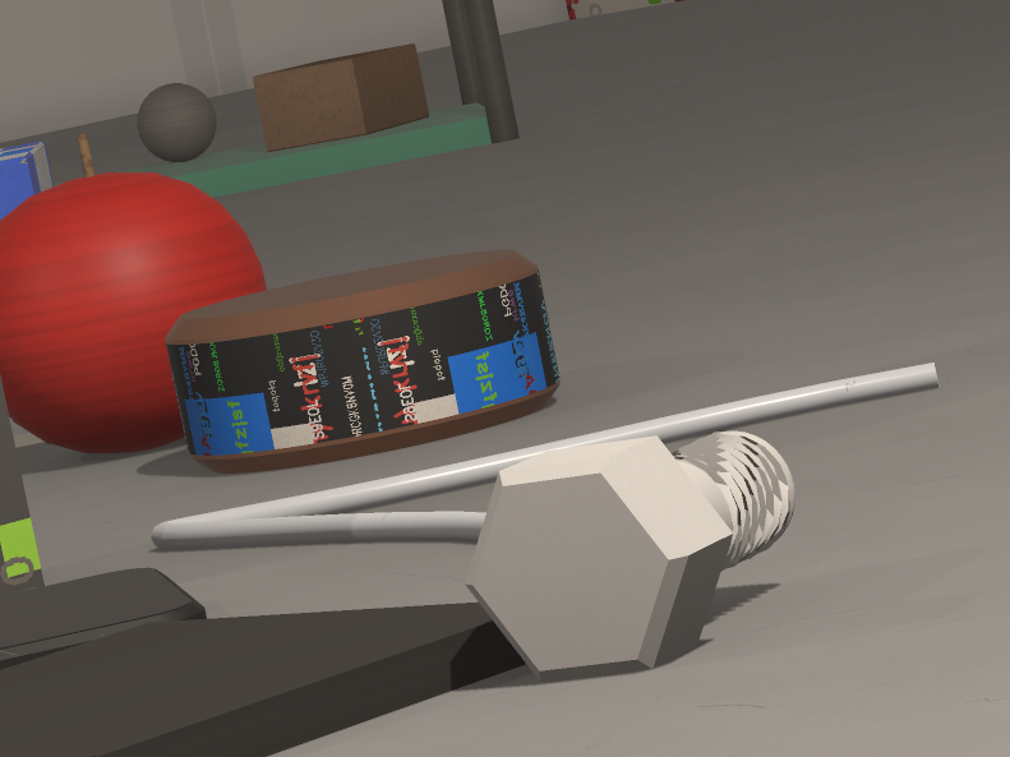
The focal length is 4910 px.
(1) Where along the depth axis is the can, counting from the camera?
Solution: 1062 mm
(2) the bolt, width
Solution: 33 mm
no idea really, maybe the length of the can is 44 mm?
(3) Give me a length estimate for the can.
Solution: 84 mm
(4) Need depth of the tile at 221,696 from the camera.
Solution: 697 mm
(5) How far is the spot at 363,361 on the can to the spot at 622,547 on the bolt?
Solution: 377 mm
